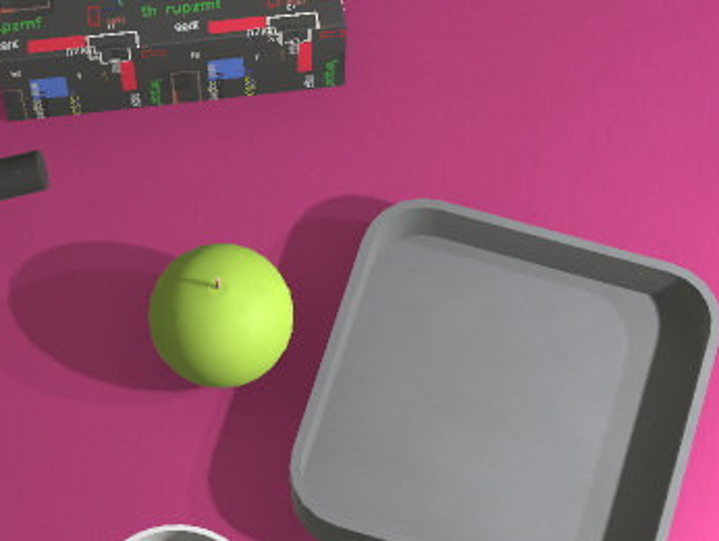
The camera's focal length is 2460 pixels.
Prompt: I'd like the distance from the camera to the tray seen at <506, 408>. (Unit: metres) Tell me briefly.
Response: Depth: 1.37 m.

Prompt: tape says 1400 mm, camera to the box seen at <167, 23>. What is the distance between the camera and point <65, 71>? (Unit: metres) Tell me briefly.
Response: It's 1.41 m away.

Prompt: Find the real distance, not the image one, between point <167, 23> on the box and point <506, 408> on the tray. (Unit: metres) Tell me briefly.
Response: 0.29 m

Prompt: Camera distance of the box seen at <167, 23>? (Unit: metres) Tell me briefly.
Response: It's 1.4 m away.

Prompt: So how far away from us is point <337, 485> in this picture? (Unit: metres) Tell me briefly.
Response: Depth: 1.35 m.

